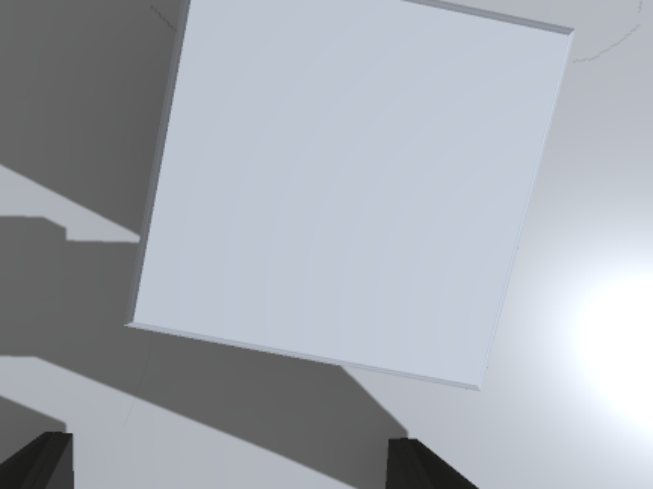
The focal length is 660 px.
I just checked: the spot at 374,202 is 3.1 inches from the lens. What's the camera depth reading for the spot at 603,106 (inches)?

5

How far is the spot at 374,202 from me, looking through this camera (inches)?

3.1

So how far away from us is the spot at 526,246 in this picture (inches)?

5.1

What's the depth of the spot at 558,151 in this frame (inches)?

5

